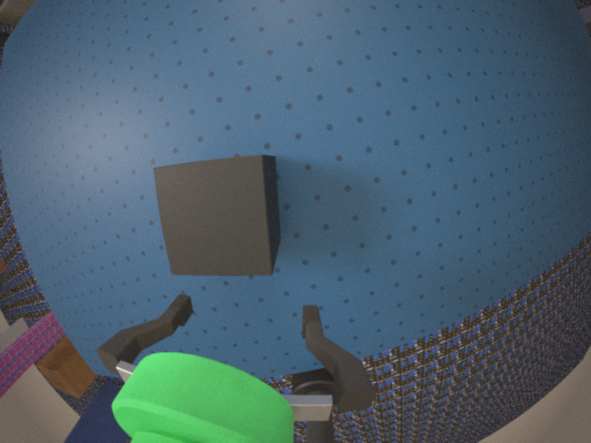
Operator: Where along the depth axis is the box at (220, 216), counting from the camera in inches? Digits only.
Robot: 6.8
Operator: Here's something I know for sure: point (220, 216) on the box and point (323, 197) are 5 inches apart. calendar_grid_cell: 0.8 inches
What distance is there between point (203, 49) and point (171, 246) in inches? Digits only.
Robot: 9
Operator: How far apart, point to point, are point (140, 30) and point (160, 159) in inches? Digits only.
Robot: 7.7
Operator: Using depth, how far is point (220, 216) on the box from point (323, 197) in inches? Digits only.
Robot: 5
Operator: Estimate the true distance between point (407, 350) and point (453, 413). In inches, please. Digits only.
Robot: 56
